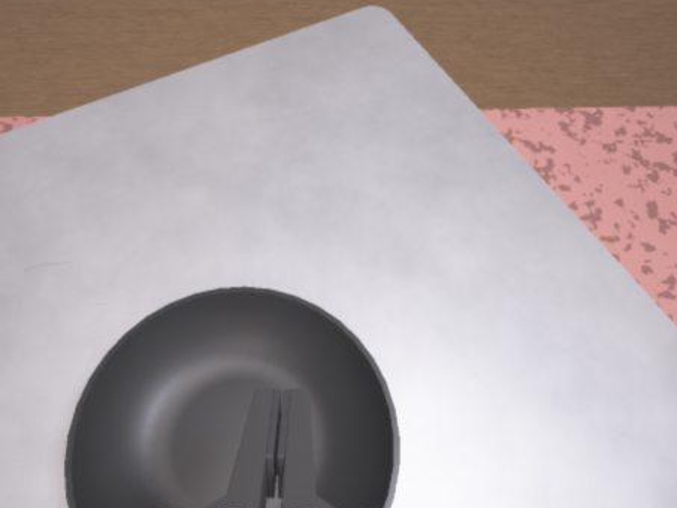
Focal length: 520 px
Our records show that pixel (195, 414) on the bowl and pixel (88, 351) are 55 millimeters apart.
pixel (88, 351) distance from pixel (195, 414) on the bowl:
55 millimeters.
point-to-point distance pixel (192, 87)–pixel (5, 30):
1271 millimeters.
